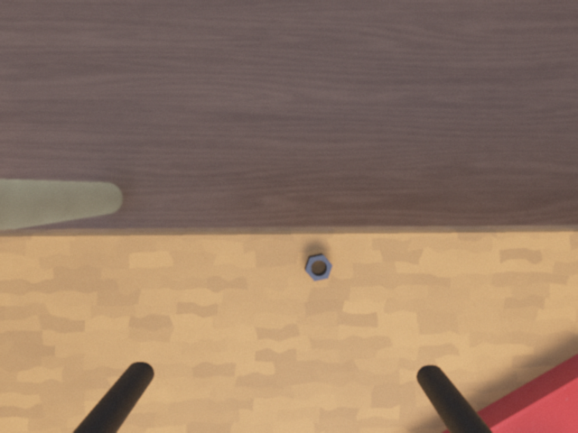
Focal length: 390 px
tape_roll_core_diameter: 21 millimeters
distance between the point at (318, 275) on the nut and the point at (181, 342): 103 millimeters
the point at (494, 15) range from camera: 1143 millimeters
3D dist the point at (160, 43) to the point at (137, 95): 157 millimeters
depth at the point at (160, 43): 1101 millimeters
